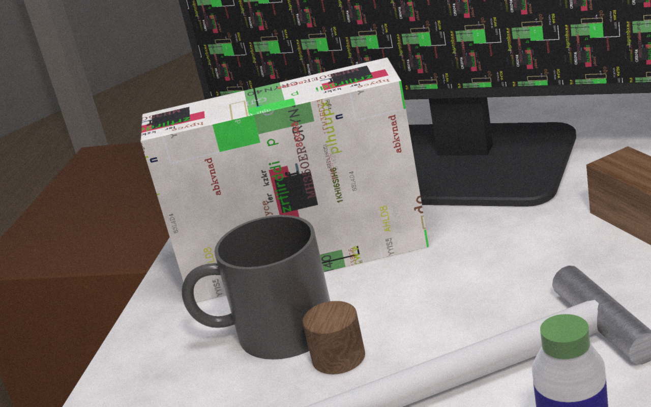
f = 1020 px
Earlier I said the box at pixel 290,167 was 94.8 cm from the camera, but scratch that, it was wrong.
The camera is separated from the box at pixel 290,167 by 89.8 cm.
